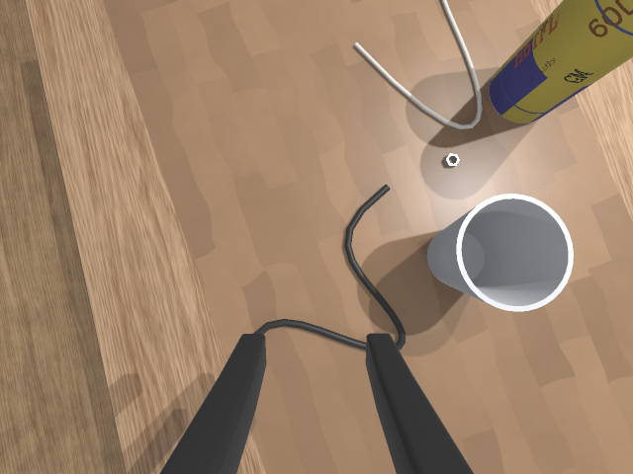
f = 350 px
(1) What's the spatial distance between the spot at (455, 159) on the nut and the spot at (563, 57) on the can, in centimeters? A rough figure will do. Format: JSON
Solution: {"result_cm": 9}
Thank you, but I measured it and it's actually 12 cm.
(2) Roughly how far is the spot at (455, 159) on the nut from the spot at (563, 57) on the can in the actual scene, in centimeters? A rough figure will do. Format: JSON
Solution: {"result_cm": 12}
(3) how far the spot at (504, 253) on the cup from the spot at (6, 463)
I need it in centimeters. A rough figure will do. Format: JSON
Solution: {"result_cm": 168}
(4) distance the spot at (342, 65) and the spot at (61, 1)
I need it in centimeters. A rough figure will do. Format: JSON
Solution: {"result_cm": 32}
